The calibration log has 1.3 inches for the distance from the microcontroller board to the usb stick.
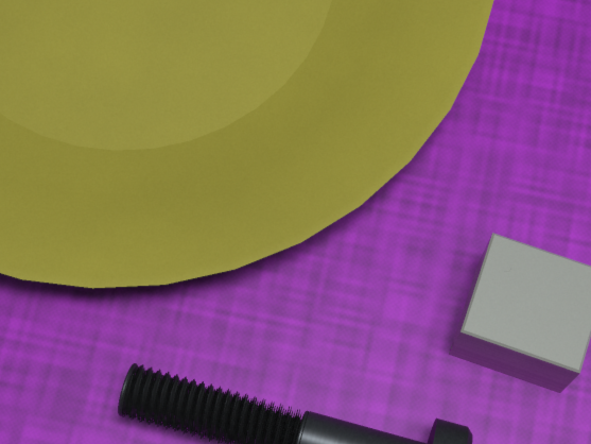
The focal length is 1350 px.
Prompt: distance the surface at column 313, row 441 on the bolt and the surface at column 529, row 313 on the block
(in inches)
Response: Roughly 2.7 inches.

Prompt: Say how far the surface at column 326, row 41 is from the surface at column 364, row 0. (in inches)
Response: ~0.7 inches

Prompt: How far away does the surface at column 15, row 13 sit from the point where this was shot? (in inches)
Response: I'd estimate 17 inches.

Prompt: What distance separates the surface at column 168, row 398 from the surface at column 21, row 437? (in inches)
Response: approx 1.9 inches

